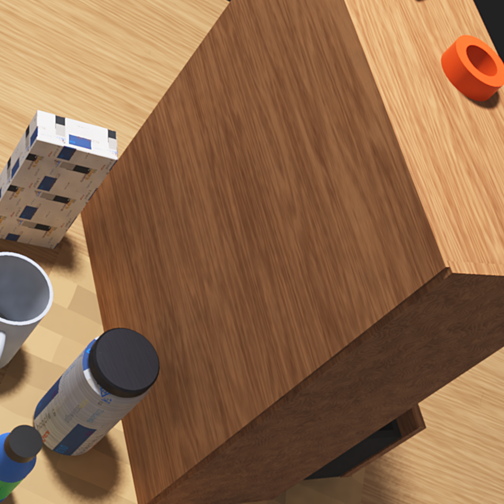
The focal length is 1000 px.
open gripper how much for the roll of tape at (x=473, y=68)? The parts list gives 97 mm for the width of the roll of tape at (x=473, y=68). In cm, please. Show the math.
True size = 9.7 cm (given)
No estimate is needed, so the answer is 9.7 cm.
